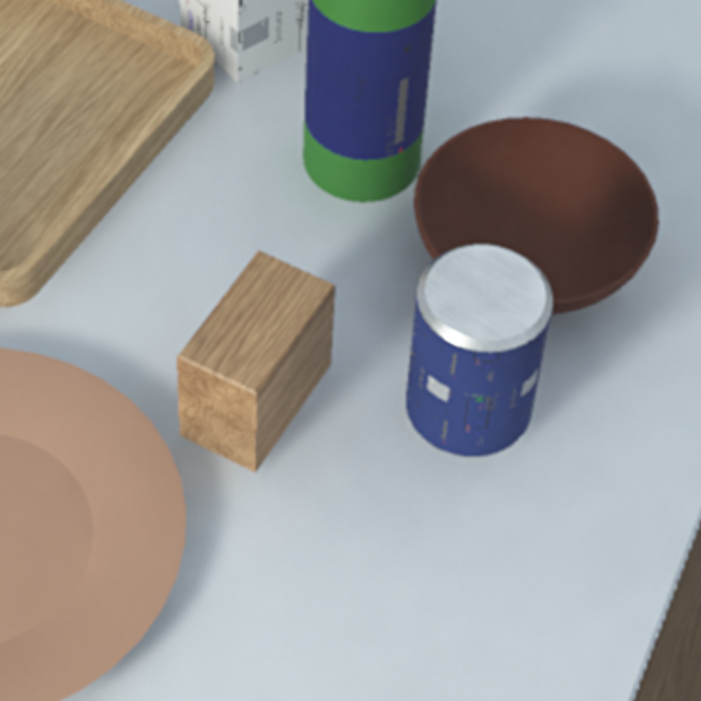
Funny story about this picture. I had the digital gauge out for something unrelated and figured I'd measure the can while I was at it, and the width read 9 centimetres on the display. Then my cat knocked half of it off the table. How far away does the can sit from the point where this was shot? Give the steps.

Real size = 9.0 cm (your figure)
Endpoints: (413, 340), (540, 361)
Size in the image = √((540 - 413)² + (361 - 340)²) = 129 px
Focal length ≈ 2070 px
Distance from the camera = focal length × real size / size in the image = 2070 × 9.0 / 129 = 144.4 cm
